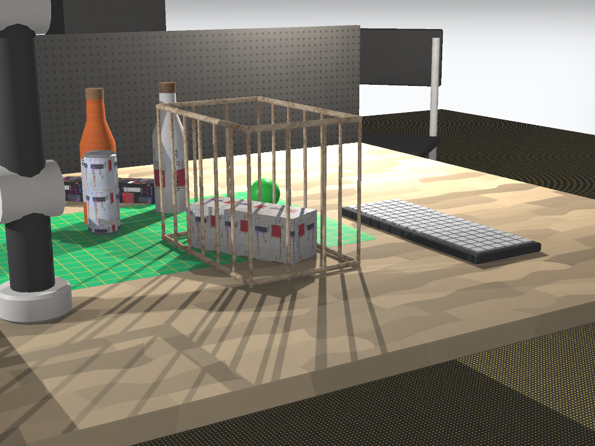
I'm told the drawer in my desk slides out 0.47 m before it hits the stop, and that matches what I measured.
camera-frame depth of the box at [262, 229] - 1.36 m.
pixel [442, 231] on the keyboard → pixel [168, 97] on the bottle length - 0.538 m.
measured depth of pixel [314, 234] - 1.387 m.
